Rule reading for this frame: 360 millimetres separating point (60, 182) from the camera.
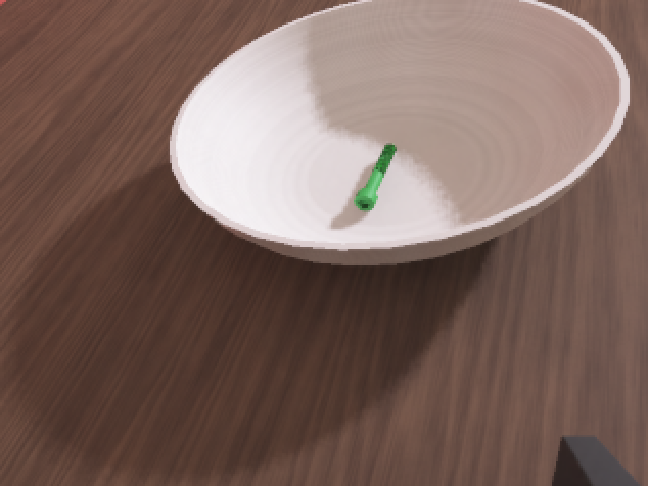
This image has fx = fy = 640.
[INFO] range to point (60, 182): 360 millimetres.
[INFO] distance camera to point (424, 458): 207 millimetres.
